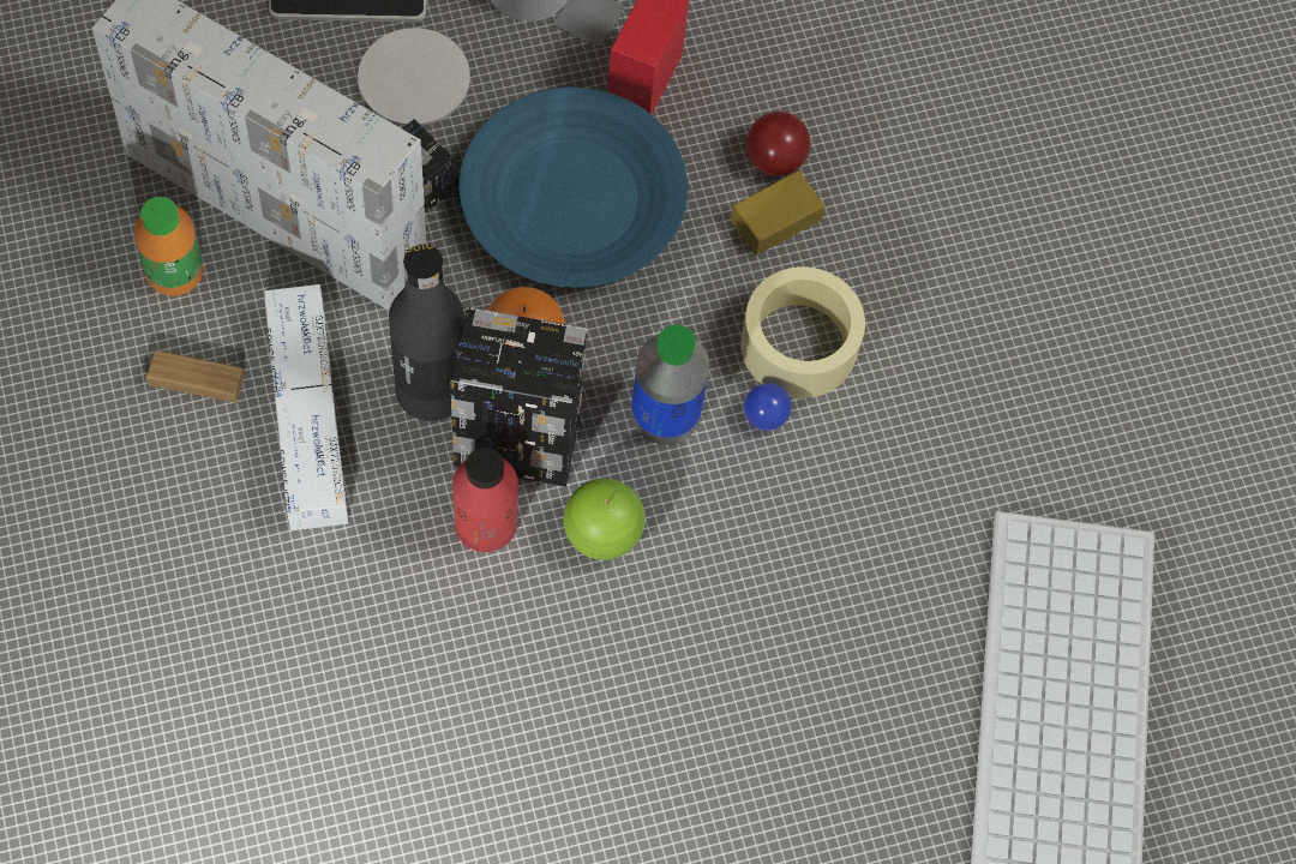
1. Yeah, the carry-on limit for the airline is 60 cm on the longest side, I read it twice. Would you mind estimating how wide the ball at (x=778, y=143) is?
My estimate is 6 cm.
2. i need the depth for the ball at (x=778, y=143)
The depth is 210 cm.
